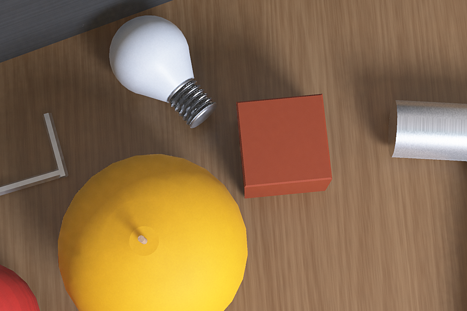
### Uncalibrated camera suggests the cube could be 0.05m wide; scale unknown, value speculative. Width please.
0.04m

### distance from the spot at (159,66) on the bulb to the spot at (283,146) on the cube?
0.07m

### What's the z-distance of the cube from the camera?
0.4m

